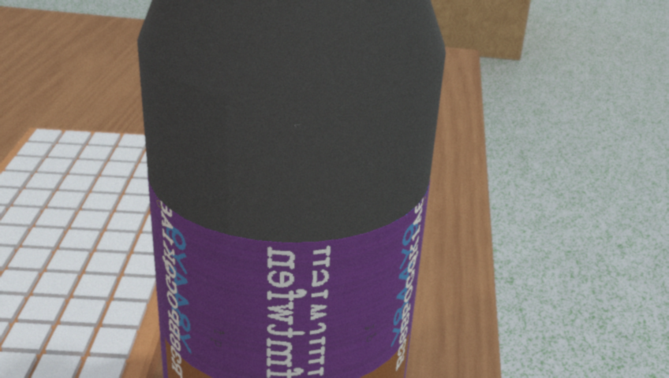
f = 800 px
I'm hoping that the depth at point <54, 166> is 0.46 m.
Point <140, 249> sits 0.408 m from the camera.
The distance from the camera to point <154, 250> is 0.215 m.
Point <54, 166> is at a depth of 0.478 m.
